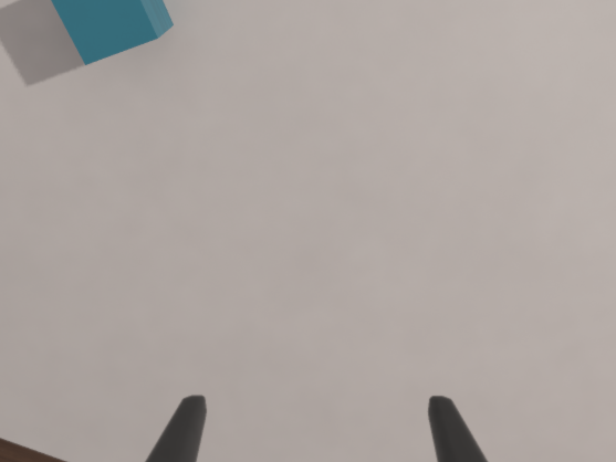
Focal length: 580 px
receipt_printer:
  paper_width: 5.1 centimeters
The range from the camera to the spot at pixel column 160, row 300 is 33 centimeters.
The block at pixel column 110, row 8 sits 22.5 centimeters from the camera.
